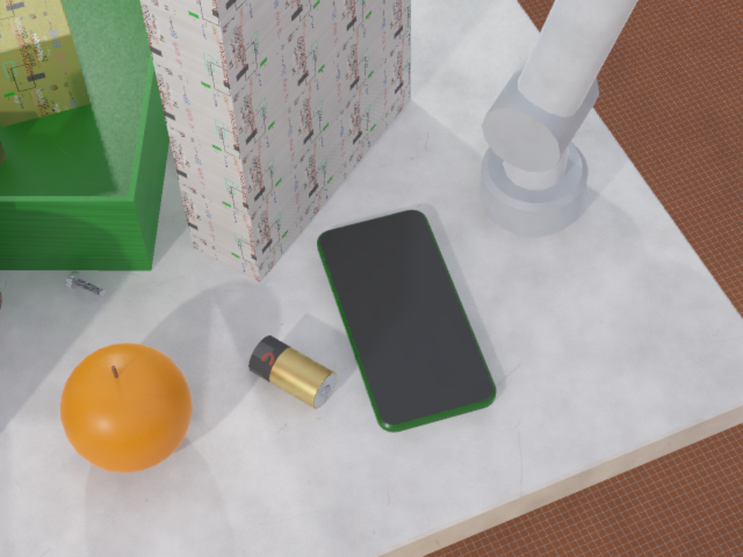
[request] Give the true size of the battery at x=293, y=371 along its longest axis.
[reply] I make the battery at x=293, y=371 about 55 millimetres.
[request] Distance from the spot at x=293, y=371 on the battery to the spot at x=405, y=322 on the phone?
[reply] That's roughly 86 millimetres.
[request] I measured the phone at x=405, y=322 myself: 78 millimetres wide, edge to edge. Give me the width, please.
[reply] 78 millimetres wide.
